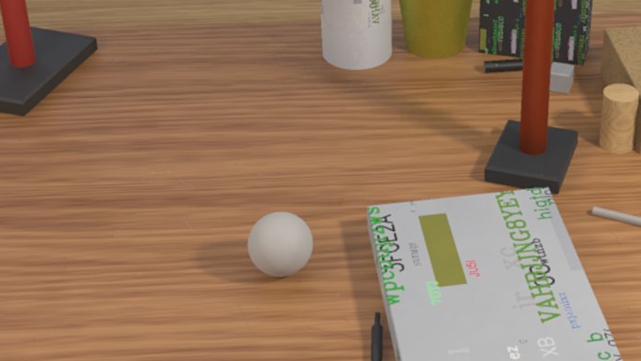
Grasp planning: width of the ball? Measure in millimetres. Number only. 41
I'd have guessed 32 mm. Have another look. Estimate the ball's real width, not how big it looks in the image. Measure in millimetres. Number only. 41
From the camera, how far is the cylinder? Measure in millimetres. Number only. 987
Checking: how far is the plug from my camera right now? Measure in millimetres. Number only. 801
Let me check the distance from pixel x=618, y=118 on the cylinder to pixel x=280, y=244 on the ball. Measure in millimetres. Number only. 287
